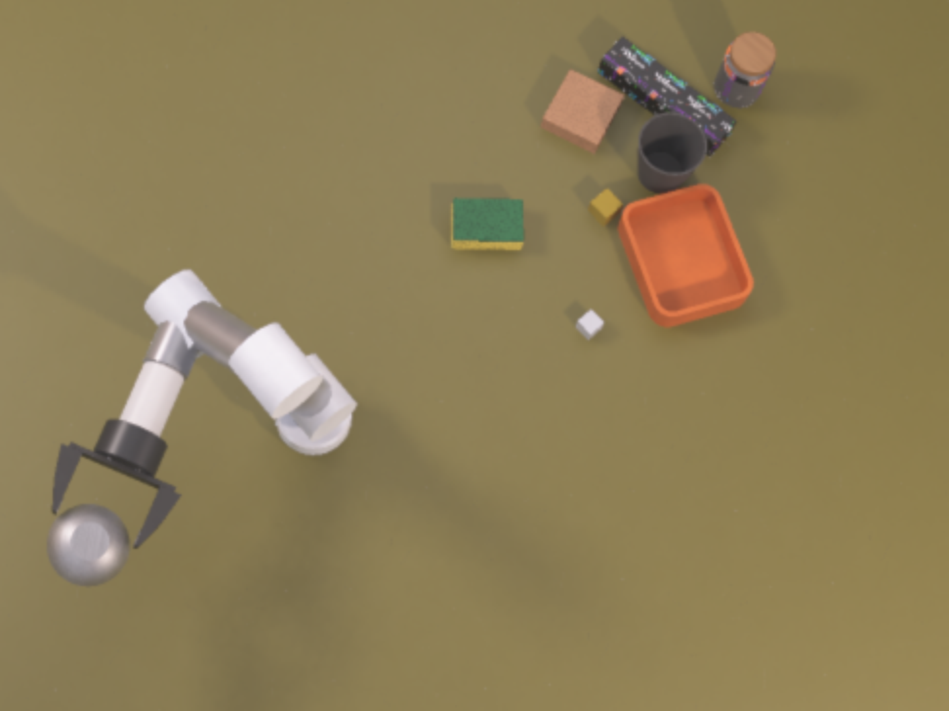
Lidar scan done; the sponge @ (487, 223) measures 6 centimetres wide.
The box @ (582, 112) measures 7 centimetres across.
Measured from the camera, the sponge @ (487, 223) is 237 centimetres away.
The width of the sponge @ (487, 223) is 6 centimetres.
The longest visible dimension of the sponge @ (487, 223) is 8 centimetres.
